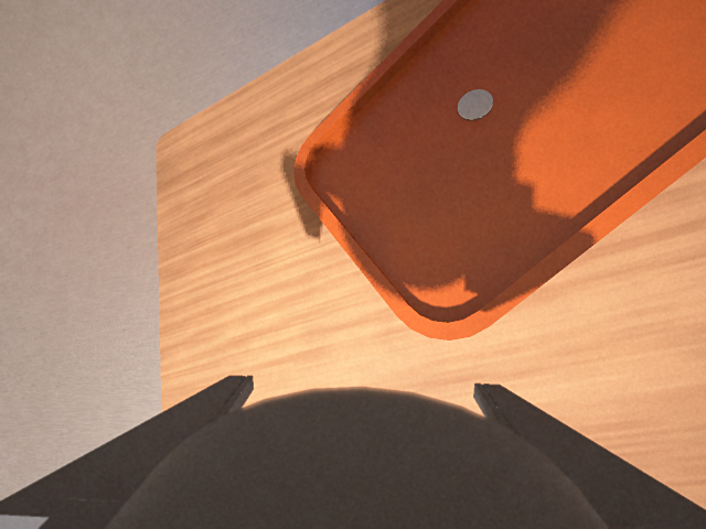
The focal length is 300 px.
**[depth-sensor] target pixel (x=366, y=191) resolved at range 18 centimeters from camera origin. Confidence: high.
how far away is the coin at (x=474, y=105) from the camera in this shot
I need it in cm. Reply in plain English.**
16.4 centimeters.

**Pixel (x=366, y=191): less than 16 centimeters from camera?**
No

